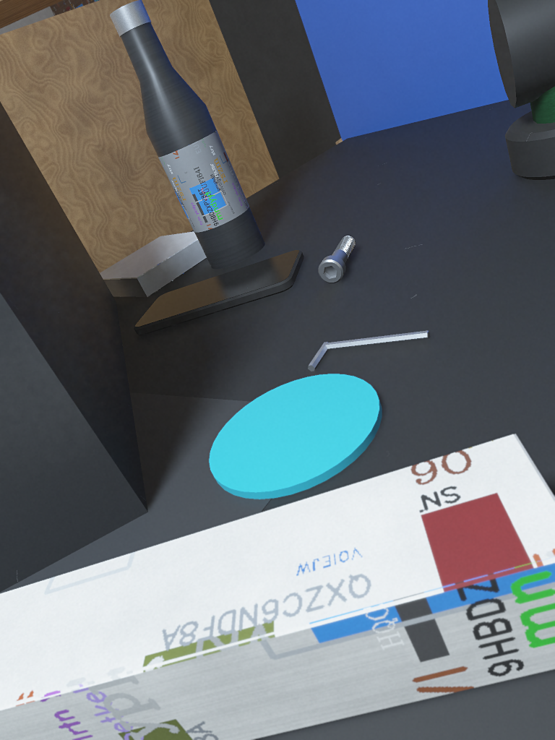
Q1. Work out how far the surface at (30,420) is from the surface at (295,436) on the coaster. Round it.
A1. About 11 centimetres

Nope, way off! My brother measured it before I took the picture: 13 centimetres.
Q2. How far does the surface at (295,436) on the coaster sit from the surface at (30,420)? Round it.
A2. 13 centimetres

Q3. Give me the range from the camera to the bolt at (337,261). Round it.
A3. About 47 centimetres

